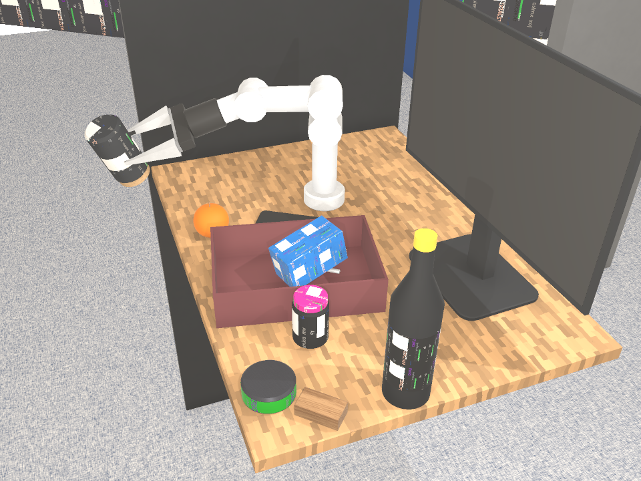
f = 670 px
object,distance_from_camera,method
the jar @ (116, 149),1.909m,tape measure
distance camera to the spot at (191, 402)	2.944m
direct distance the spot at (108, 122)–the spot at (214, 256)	0.555m
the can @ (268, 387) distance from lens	1.404m
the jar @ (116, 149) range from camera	1.909m
